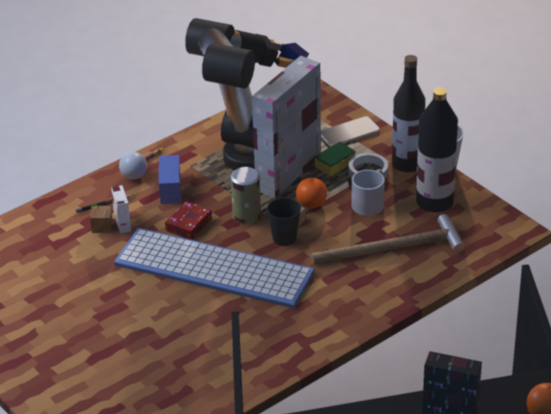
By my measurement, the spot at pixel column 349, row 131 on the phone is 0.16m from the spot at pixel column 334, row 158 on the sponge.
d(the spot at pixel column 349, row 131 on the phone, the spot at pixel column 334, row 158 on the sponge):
0.16m
